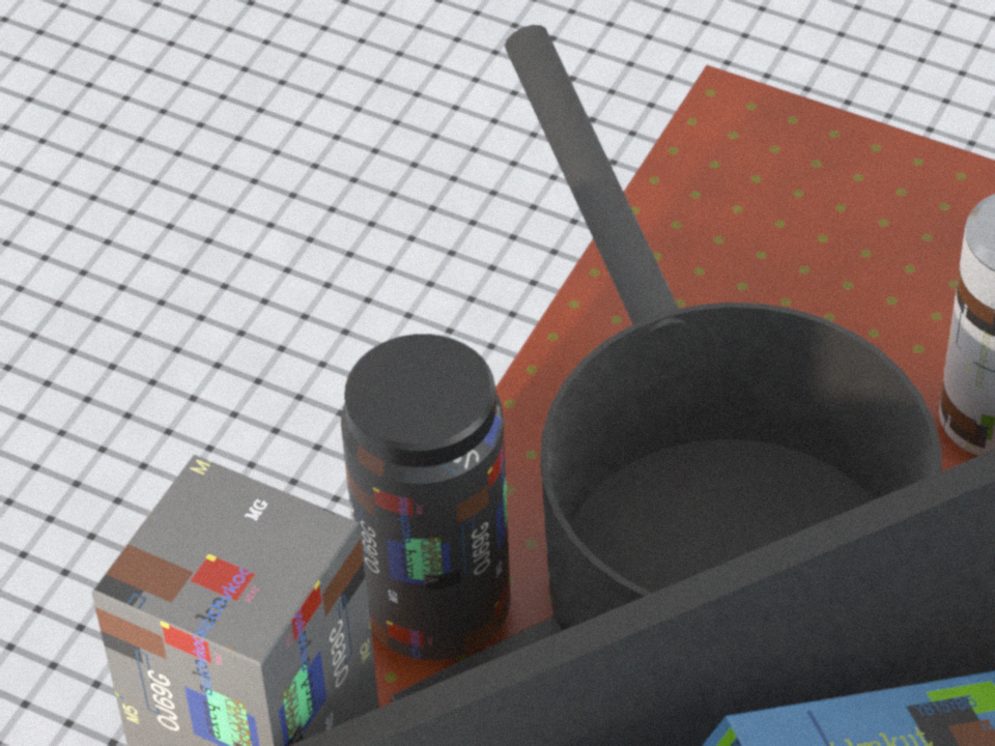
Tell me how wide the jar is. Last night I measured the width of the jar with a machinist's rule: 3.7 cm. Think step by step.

Physical span ≈ 3.7 cm (your figure)
There's nothing to calculate: the width is 3.7 cm.
